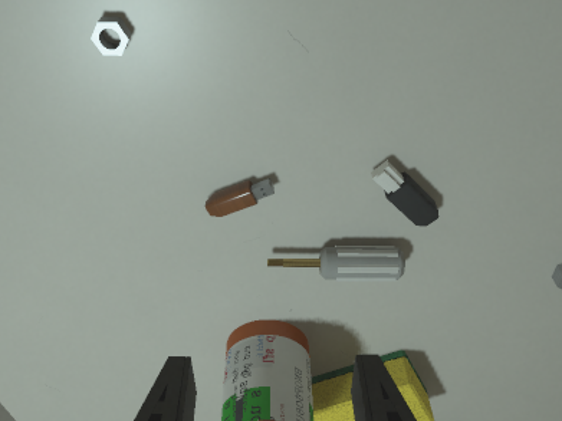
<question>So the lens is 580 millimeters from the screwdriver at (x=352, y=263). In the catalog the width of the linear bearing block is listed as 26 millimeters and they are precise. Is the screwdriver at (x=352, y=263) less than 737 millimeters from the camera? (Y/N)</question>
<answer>Y</answer>
